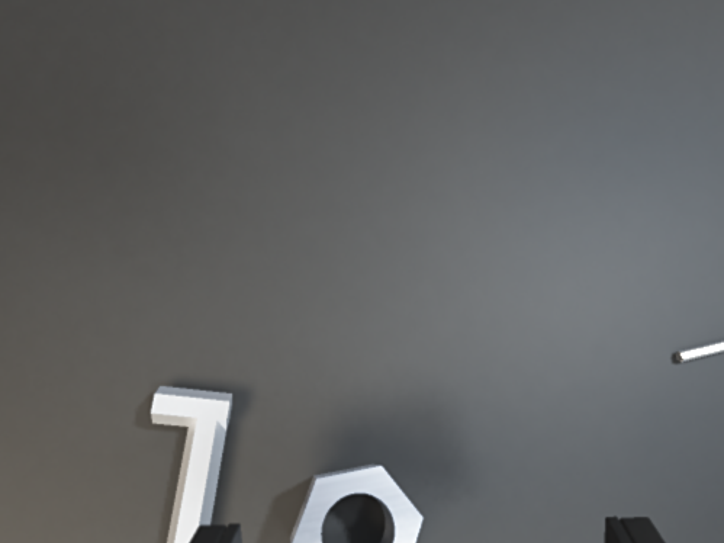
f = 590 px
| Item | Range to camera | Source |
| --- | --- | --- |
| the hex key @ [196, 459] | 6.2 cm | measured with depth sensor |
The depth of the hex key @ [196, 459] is 6.2 cm.
